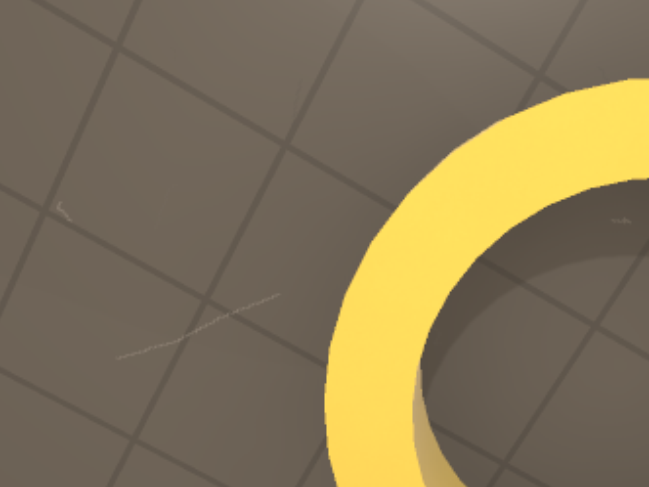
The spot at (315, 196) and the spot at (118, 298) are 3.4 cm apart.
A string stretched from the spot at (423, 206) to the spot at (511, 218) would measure 1.1 cm.
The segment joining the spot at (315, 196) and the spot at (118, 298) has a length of 3.4 cm.
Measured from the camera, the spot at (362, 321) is 8.9 cm away.
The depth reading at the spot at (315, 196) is 10.8 cm.
